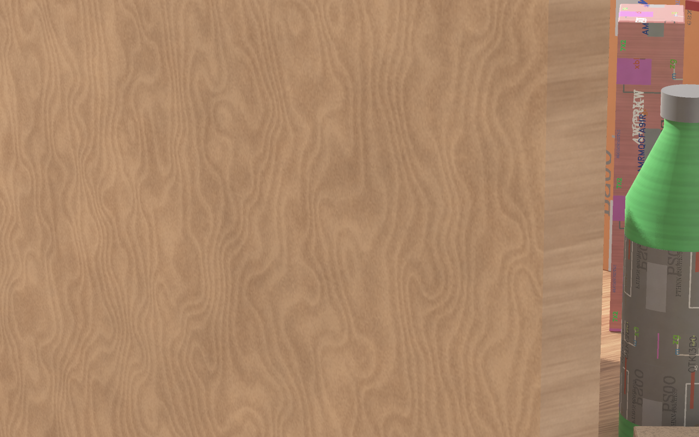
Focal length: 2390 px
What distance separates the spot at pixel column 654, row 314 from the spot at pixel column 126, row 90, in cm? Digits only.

44.3

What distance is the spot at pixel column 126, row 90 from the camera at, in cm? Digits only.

85.8

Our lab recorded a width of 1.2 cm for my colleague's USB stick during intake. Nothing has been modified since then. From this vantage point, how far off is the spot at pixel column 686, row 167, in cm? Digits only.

120.5

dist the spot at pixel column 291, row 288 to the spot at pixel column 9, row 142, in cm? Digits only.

23.1

